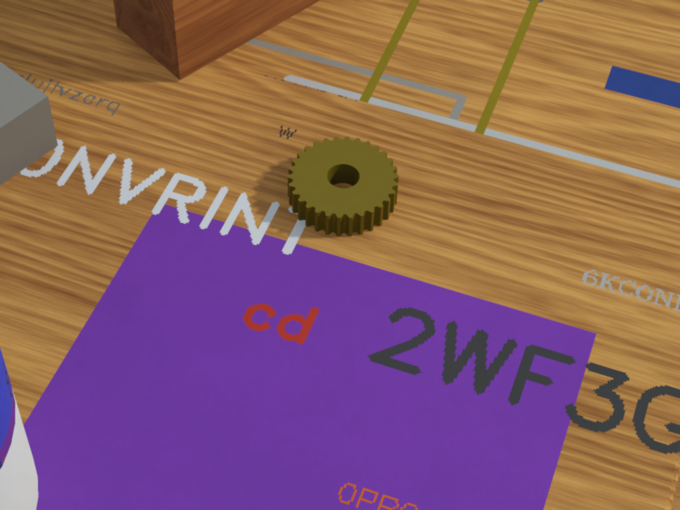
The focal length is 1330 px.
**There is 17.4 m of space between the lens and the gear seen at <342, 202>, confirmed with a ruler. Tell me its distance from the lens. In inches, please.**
That 17.4 m doesn't fit this picture. I'd estimate 17.4 inches.

